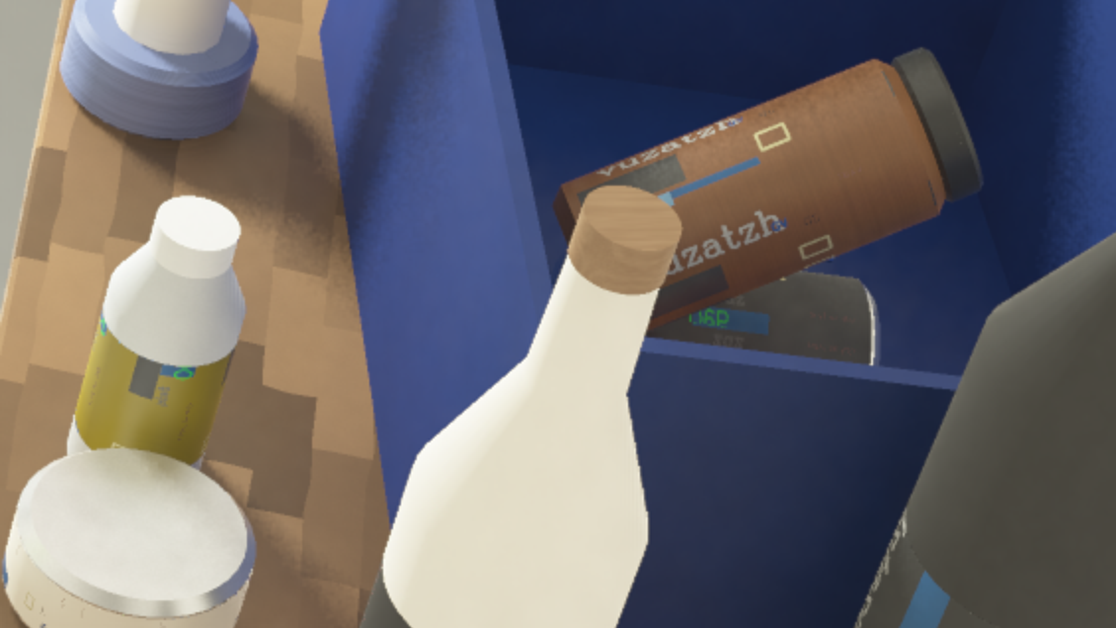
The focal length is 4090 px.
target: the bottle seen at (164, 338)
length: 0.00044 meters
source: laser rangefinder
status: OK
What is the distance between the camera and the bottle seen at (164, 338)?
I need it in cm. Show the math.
0.00044 meters can't be right, so I'll go by the picture.
Actual size ≈ 9.6 cm
Edge pixels: (136, 449), (204, 199)
Size in the image = sqrt((204 - 136)^2 + (449 - 199)^2) = 259 px
Distance = focal length * actual size / size in the image = 4090 * 9.6 / 259 = 151.6 cm
